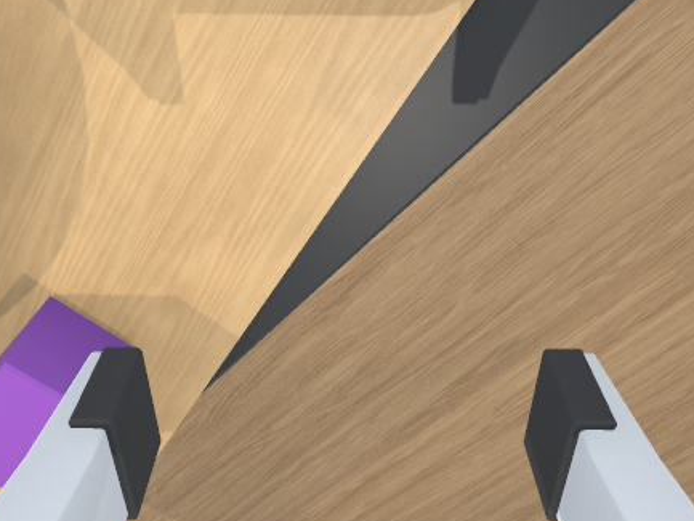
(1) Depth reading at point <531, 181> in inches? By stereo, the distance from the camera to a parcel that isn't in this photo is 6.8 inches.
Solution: 34.2 inches.
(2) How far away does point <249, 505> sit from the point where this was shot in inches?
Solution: 49.9 inches.
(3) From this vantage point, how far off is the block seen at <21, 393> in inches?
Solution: 7.9 inches.
